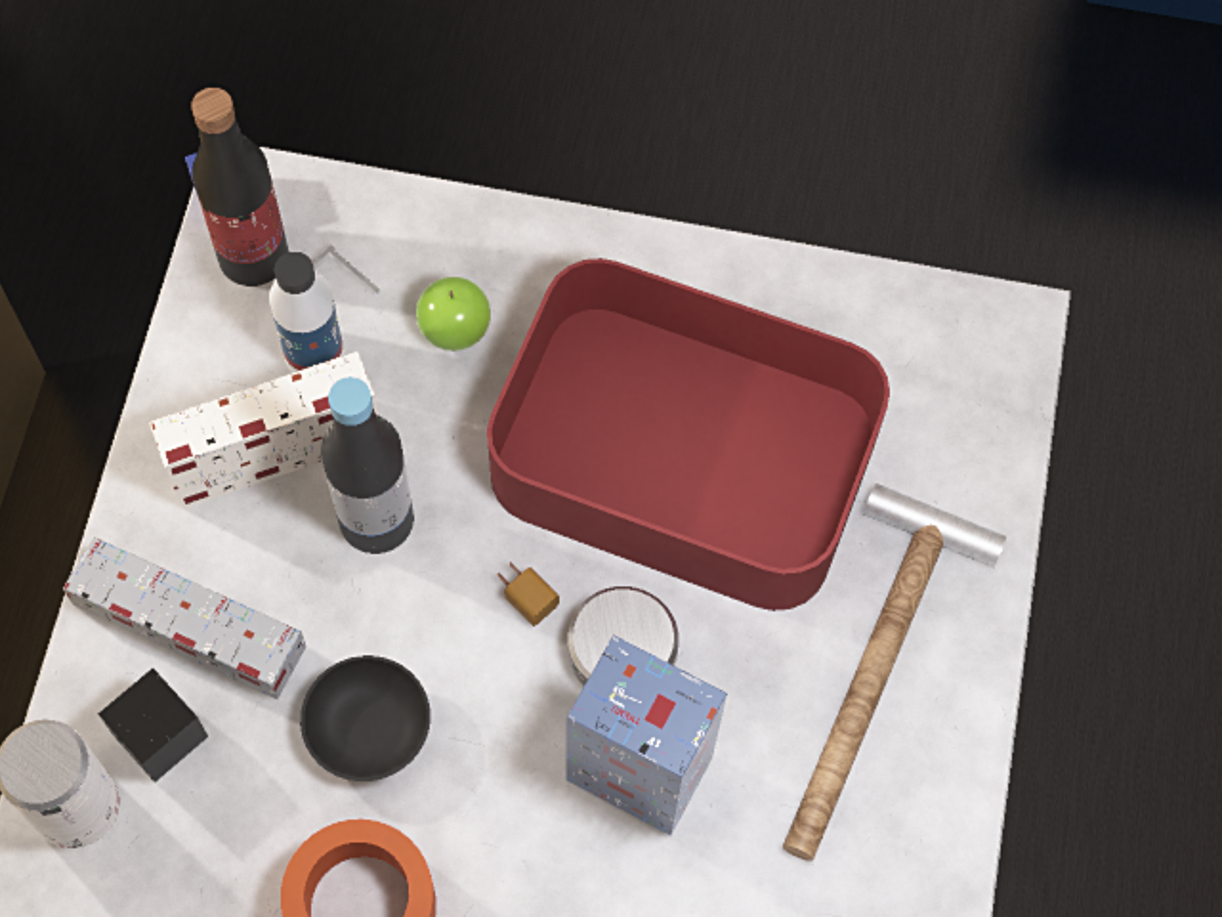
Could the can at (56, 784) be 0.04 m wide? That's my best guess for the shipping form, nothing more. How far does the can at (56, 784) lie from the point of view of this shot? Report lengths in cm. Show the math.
True size: about 6.4 cm
Opposite edges: (22, 815), (92, 752)
Size in the image = sqrt((92 - 22)^2 + (815 - 752)^2) = 94 px
Focal length: about 2140 px
Depth = focal length * true size / size in the image = 2140 * 6.4 / 94 = 145.7 cm
